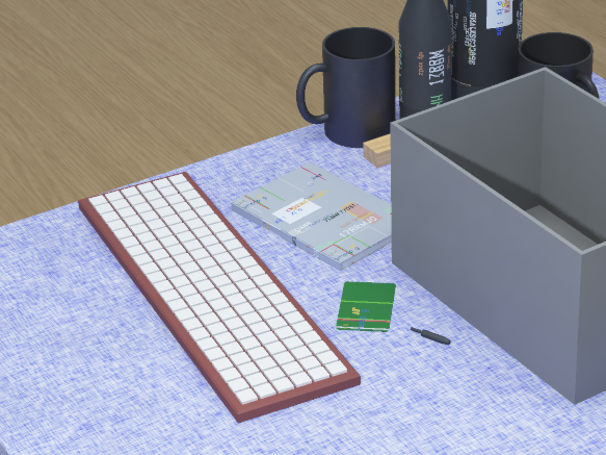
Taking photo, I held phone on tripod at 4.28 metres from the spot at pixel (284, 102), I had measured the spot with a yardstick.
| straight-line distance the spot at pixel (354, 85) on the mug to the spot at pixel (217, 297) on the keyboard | 0.36 metres |
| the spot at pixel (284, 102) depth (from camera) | 4.28 metres |
